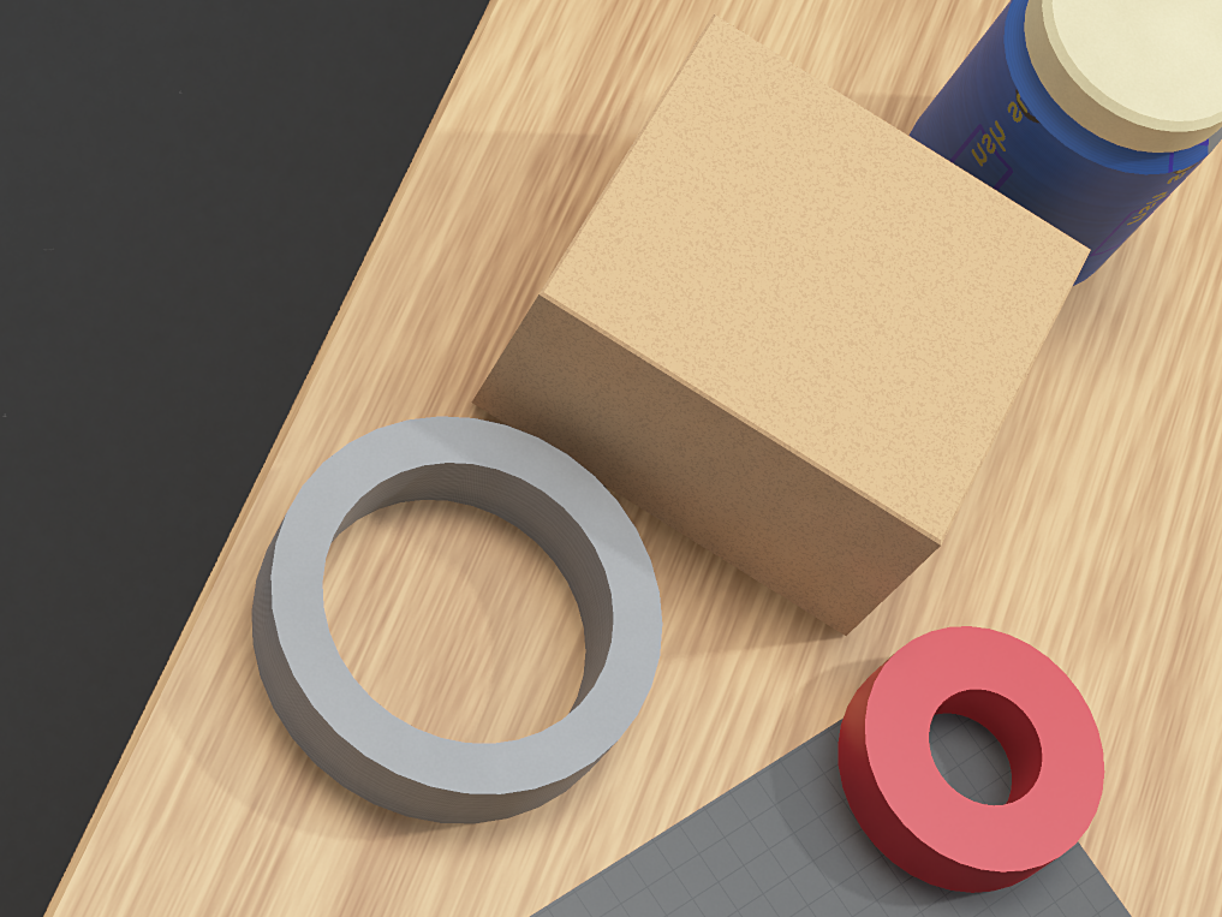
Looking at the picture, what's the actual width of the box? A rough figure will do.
About 12 cm across.
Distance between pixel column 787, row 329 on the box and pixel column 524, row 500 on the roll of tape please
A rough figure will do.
About 8 cm apart.
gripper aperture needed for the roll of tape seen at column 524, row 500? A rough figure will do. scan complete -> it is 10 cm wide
10 cm wide.
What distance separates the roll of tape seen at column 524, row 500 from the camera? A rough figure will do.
Depth: 78 cm.
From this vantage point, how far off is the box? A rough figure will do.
Depth: 77 cm.
